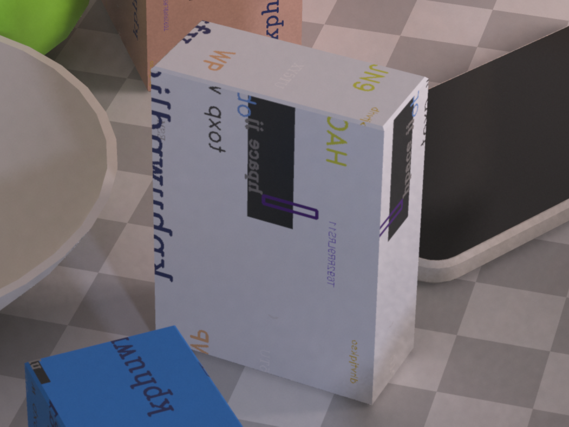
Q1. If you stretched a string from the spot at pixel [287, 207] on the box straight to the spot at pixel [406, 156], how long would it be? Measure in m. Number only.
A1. 0.03

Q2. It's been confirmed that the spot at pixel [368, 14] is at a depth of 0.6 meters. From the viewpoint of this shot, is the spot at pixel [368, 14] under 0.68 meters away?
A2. Yes.

